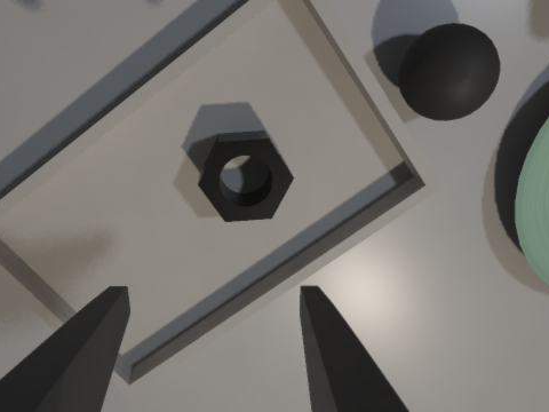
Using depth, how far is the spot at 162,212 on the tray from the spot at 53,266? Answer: 66 millimetres
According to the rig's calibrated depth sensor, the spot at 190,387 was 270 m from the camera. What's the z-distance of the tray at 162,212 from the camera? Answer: 233 millimetres
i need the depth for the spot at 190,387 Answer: 270 m can't be right. It looks like about 274 millimetres.
